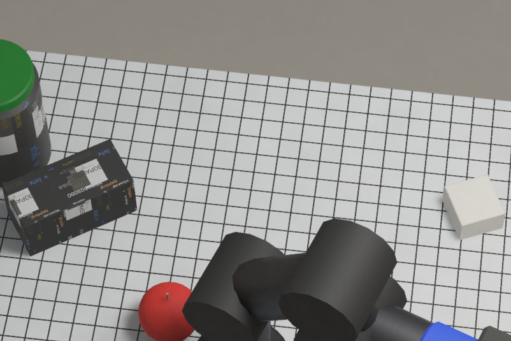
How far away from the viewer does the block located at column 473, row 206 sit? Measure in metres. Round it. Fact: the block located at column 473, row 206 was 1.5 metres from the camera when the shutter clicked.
1.5 metres
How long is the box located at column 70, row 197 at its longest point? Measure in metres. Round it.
Roughly 0.1 metres
